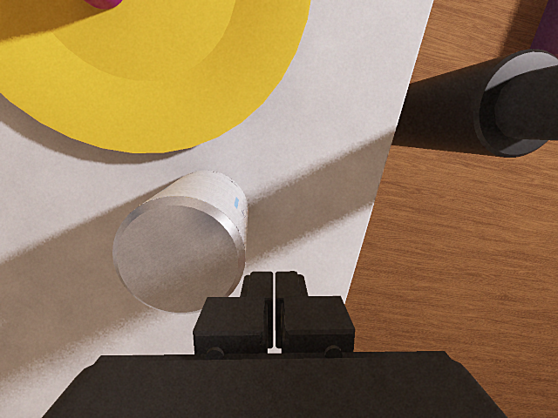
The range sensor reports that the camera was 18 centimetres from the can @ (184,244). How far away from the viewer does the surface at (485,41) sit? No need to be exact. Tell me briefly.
The distance between the lens and the surface at (485,41) is 130 centimetres.
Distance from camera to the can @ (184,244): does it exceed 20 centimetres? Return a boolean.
false
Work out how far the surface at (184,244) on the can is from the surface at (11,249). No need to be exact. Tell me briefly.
From the surface at (184,244) on the can to the surface at (11,249) it is 25 centimetres.
